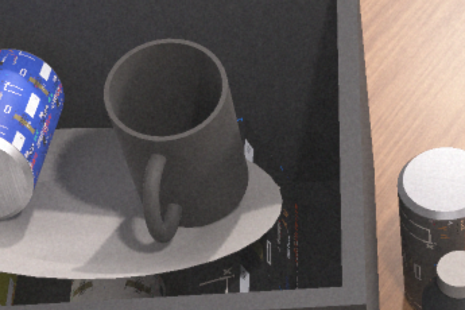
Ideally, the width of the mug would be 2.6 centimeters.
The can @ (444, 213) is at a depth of 93 centimeters.
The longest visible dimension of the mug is 12.5 centimeters.
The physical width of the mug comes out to 7.3 centimeters.
